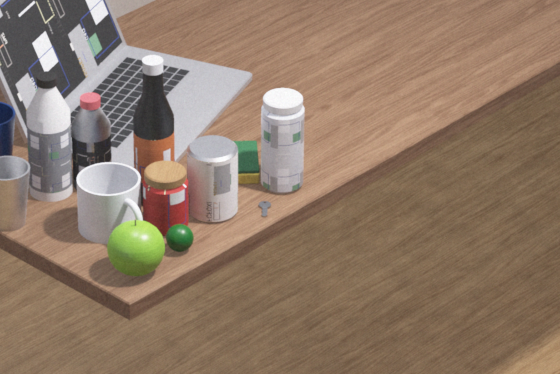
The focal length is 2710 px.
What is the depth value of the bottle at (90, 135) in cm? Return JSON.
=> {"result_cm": 396}
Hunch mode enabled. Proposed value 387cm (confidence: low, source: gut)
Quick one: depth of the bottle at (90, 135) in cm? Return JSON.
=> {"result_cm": 396}
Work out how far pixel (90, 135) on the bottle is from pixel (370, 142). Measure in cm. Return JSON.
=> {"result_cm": 46}
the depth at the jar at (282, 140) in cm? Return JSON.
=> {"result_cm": 397}
